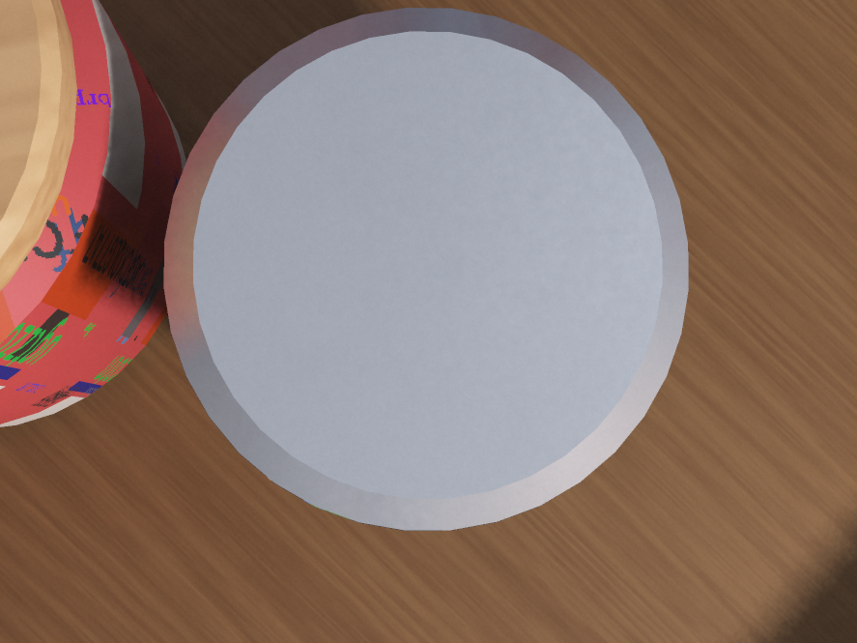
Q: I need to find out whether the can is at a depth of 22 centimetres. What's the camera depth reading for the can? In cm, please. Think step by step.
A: Actual span ≈ 6.5 cm
Edges: (164, 269), (687, 269)
Span in the image = 687 - 164 = 523 px
Focal length ≈ 1780 px
Depth = focal length × actual span / span in the image = 1780 × 6.5 / 523 = 22.1 cm
